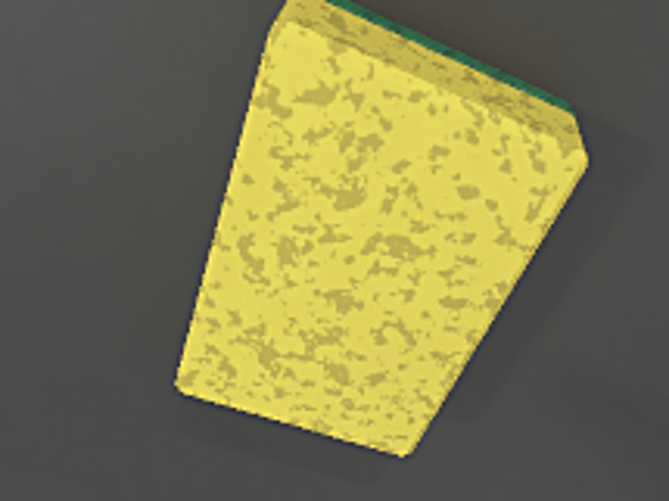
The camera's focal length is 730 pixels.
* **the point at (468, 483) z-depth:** 24.5 centimetres
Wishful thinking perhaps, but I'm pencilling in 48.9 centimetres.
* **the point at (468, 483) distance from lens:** 24.5 centimetres
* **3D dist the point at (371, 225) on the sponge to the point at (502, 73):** 4.5 centimetres
